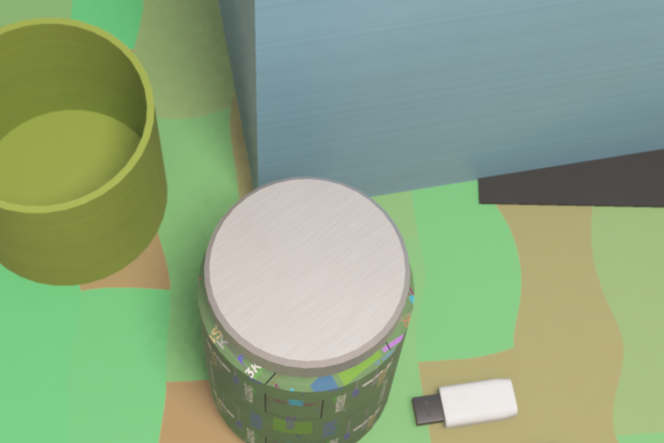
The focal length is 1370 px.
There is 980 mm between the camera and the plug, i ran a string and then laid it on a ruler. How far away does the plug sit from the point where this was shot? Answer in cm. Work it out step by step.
Distance ≈ 98.0 cm, as given
Answer: 98.0 cm
